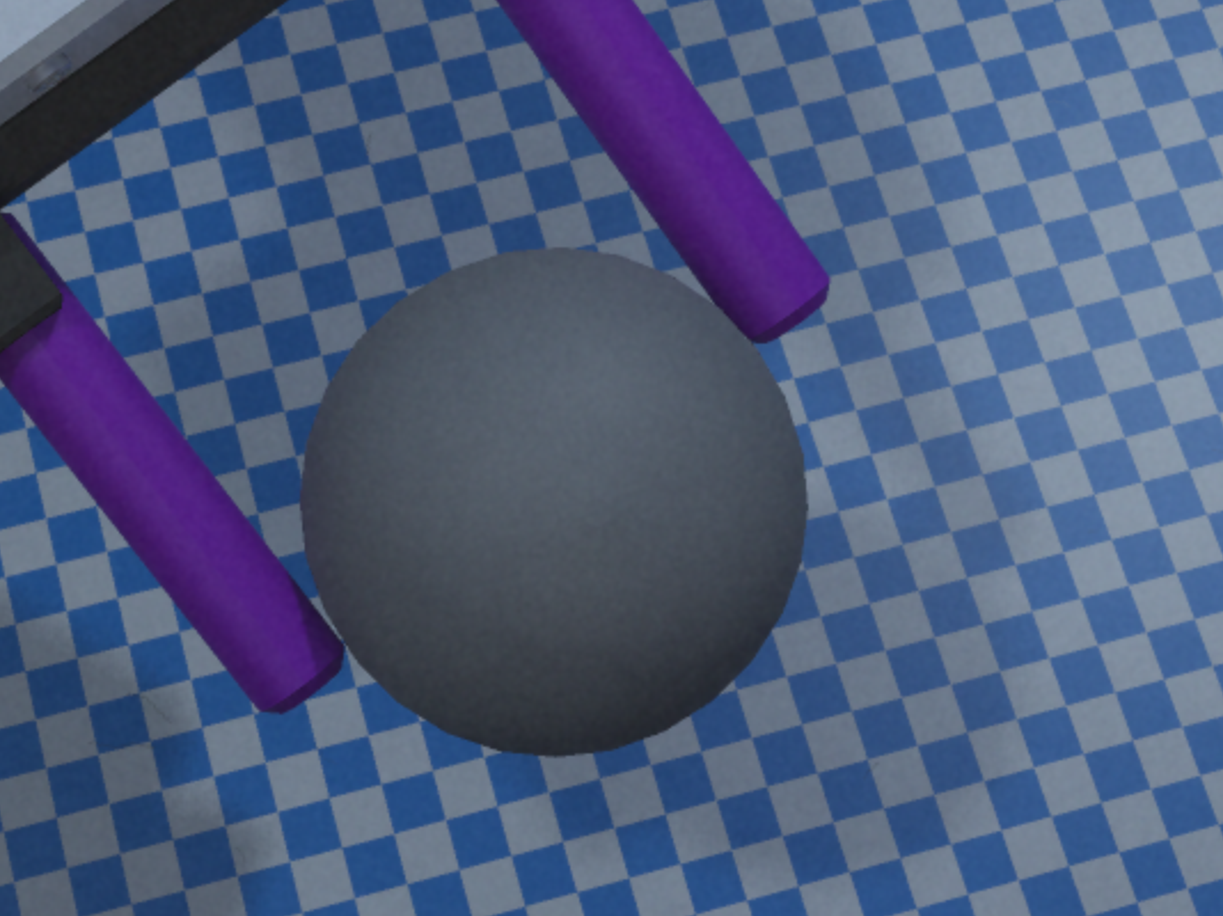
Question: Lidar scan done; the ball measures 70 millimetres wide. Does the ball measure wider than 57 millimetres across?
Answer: Yes.

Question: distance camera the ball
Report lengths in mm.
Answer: 329 millimetres.

